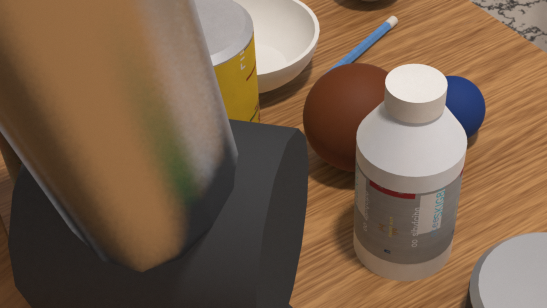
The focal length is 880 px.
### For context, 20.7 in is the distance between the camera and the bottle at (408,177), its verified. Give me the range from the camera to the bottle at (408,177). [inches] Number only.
20.7

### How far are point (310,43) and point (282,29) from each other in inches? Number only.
1.8

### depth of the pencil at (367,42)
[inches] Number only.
30.6

